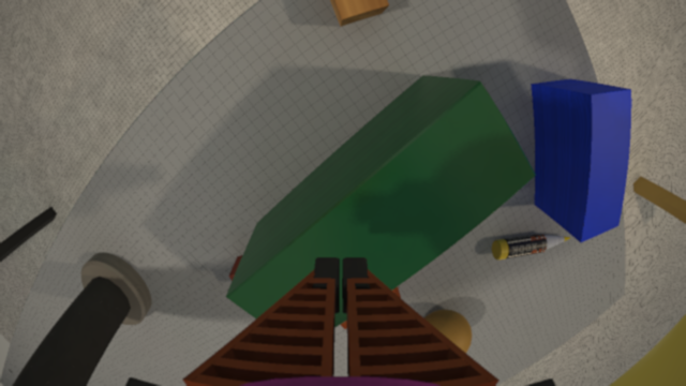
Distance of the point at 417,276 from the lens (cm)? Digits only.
27.3
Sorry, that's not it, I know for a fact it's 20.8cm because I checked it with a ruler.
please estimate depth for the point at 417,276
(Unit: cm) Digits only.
20.8
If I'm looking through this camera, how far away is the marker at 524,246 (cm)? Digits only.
18.8
